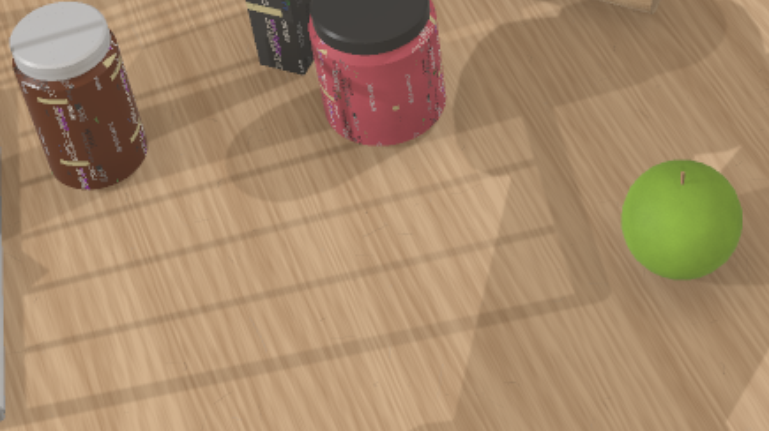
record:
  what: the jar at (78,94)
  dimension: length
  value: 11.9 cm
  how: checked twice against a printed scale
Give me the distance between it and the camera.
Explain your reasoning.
Real size = 11.9 cm (given)
Opposite edges: (48, 4), (108, 185)
Apparent size = sqrt((108 - 48)^2 + (185 - 4)^2) = 191 px
Focal length ≈ 1770 px
Distance from the camera = focal length * real size / apparent size = 1770 * 11.9 / 191 = 110.3 cm
